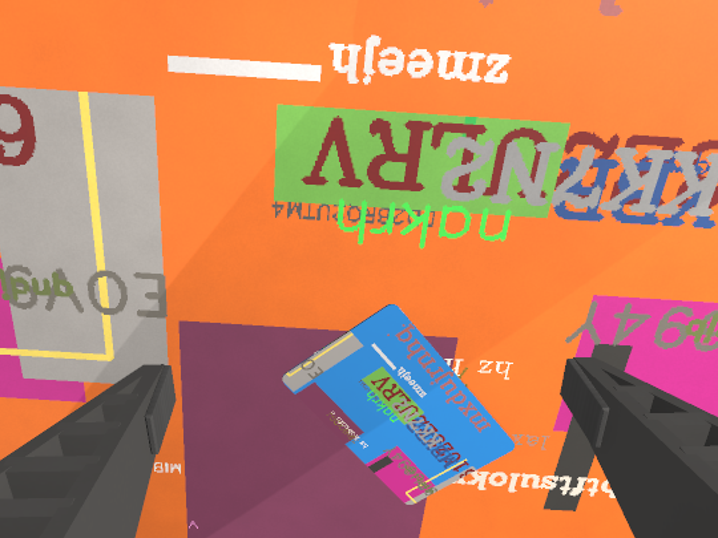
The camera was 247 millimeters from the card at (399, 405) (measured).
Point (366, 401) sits 245 millimeters from the camera.
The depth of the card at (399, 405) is 247 millimeters.
